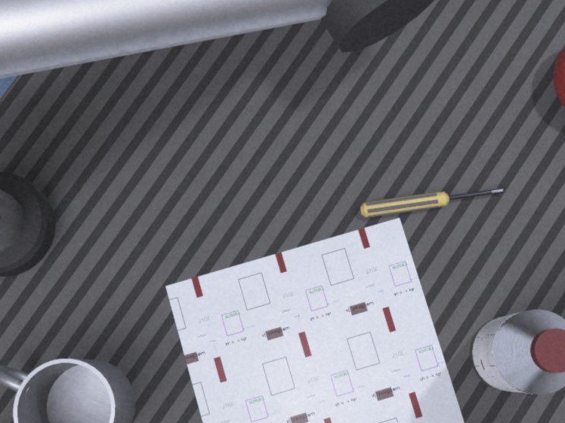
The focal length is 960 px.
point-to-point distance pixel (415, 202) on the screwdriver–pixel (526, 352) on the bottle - 19.2 cm.
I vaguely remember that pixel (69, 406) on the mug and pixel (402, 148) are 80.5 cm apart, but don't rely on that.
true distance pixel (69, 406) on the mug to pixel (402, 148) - 36.1 cm.
